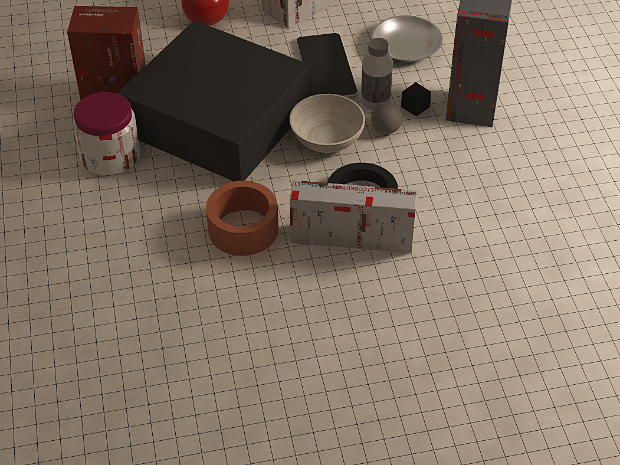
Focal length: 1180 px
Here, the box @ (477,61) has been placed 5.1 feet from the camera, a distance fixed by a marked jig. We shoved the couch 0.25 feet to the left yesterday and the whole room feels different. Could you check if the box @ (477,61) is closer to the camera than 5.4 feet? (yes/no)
yes
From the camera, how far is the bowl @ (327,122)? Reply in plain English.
The z-distance from the camera to the bowl @ (327,122) is 5.4 feet.
